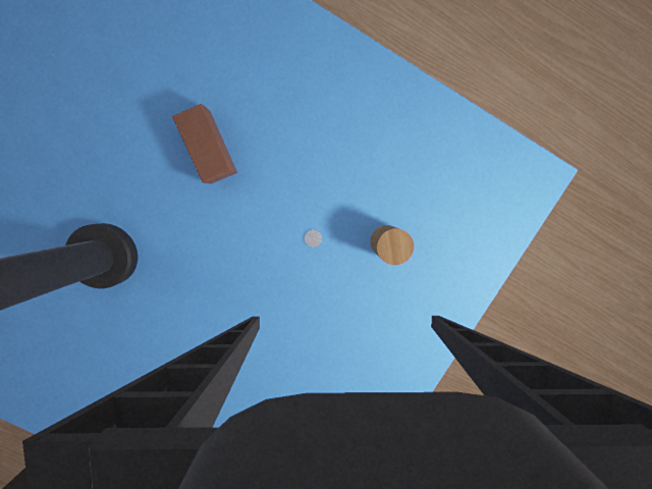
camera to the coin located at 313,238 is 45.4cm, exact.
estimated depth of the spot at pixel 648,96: 126.8cm
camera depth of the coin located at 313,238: 45.4cm
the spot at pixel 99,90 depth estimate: 42.1cm
